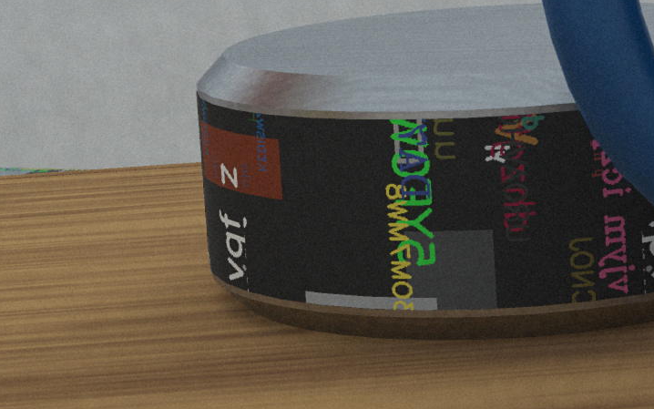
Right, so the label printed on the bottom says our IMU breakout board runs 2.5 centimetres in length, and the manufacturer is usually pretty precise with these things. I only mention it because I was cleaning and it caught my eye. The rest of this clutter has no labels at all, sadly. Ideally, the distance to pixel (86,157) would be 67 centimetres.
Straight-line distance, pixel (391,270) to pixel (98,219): 11.5 centimetres.
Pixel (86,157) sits 476.5 centimetres from the camera.
